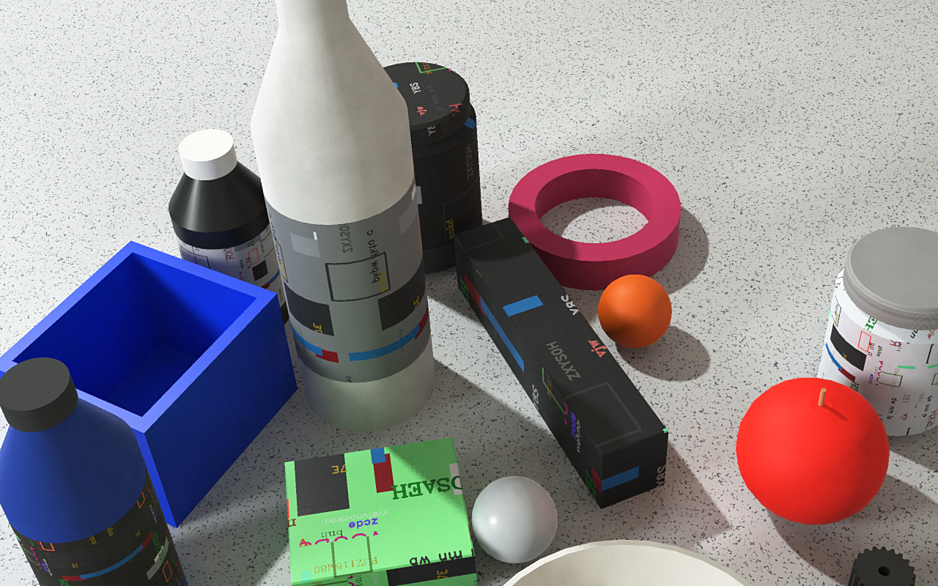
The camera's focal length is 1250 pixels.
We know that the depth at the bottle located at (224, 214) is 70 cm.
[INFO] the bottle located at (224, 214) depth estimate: 70 cm
